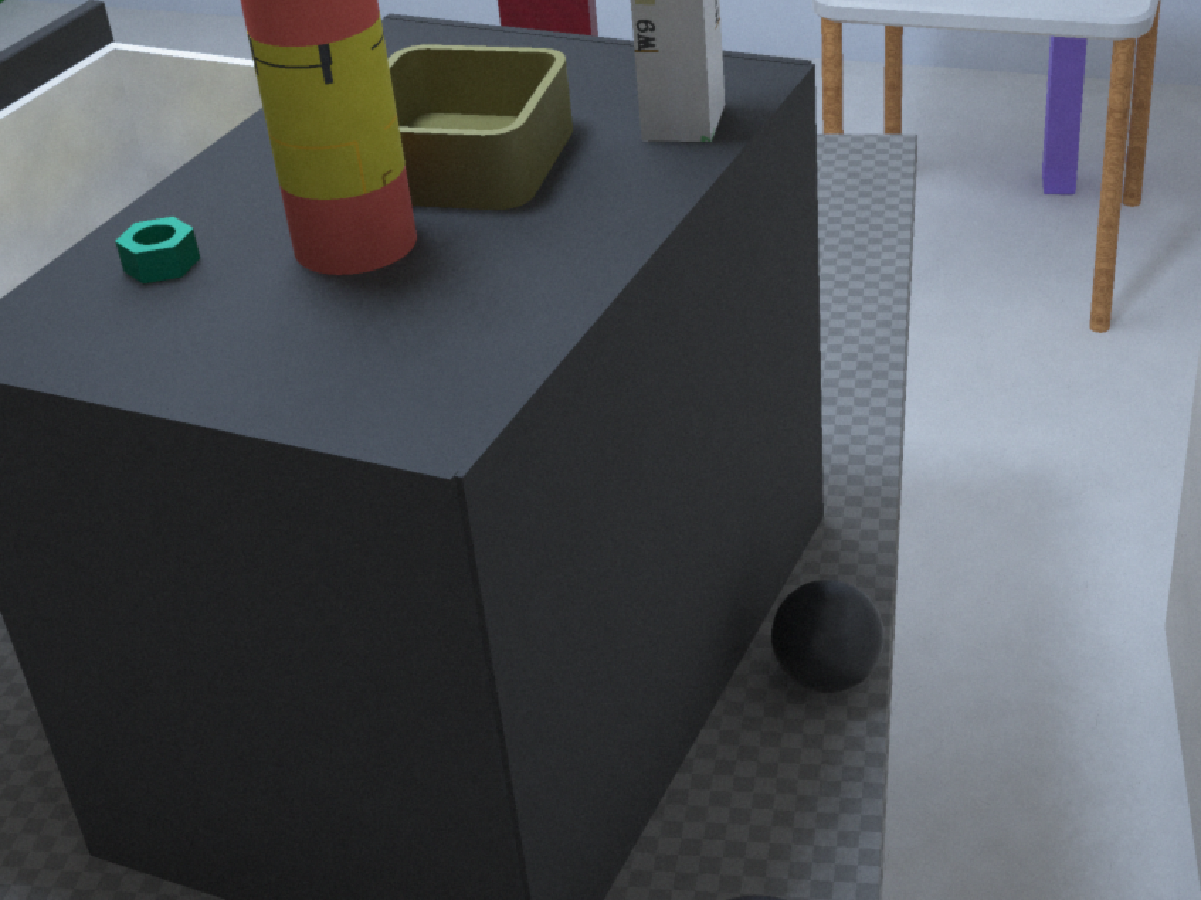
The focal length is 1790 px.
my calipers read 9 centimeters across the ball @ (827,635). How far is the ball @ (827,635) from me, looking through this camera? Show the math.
True size = 9.0 cm (your figure)
Edge pixels: (772, 636), (882, 636)
Size in pixels = 882 - 772 = 110 px
Distance from the camera = focal length · true size / size in pixels = 1790 · 9.0 / 110 = 146.5 cm
